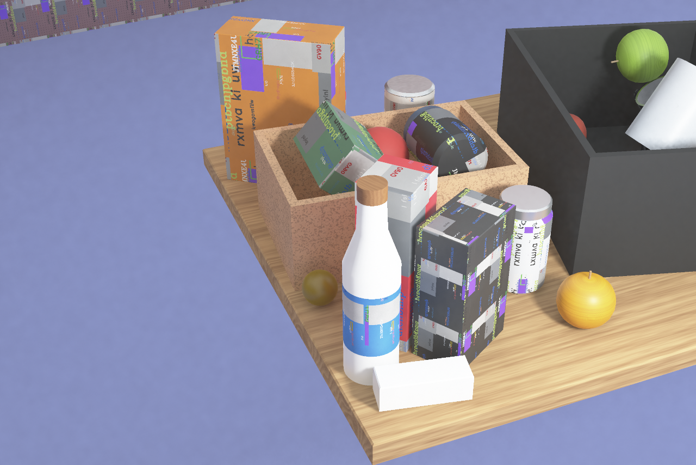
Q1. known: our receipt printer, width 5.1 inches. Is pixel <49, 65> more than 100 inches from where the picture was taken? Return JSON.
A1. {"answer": true}

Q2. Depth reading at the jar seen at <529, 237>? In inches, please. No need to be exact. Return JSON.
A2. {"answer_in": 42}

